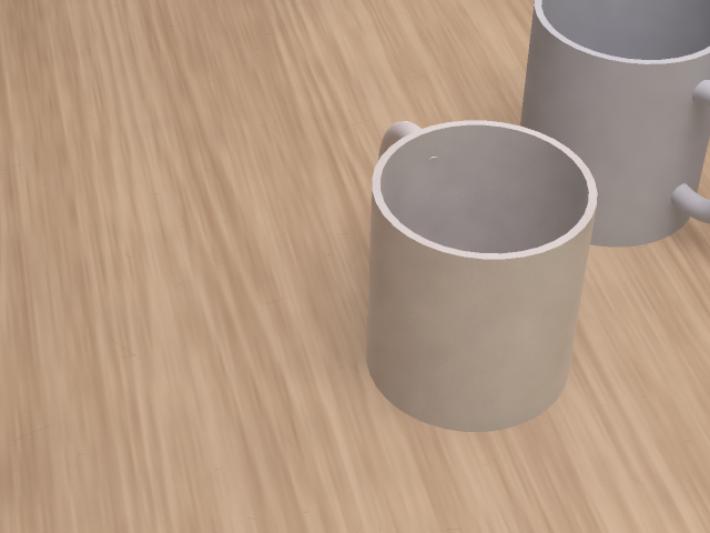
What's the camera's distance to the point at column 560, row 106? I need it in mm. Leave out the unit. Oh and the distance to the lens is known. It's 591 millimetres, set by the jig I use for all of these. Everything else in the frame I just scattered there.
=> 591
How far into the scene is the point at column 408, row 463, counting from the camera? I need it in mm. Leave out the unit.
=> 529
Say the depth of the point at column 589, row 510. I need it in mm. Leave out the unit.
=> 514
